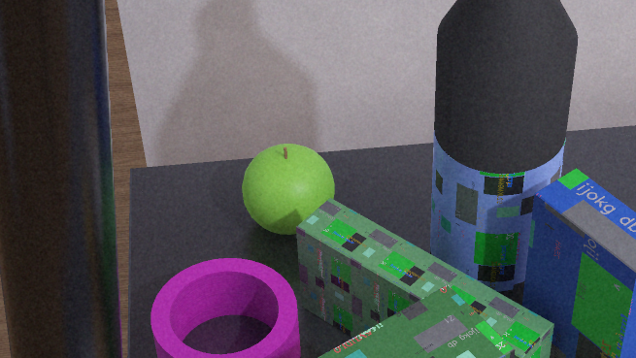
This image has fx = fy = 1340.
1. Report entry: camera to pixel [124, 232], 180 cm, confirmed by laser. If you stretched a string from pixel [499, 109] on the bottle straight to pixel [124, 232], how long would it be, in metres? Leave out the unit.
1.097
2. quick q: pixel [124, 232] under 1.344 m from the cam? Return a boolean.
false
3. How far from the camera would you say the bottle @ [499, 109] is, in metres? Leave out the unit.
0.771
